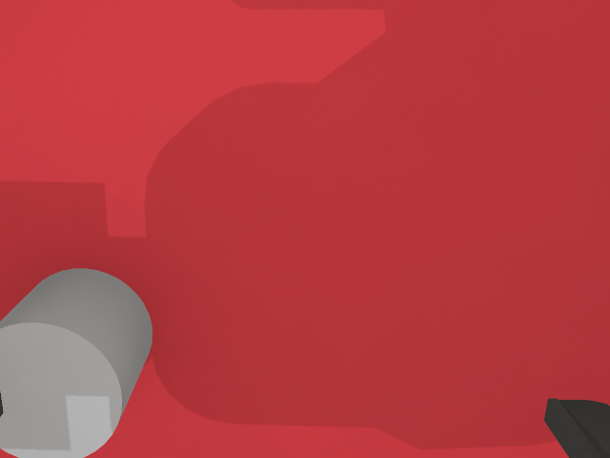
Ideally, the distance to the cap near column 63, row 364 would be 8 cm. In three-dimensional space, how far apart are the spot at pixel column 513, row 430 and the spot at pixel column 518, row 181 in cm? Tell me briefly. approx 5.2 cm
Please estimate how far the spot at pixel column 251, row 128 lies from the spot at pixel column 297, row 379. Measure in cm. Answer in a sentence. My estimate is 5 cm.
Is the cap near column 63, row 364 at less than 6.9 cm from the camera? Nope.
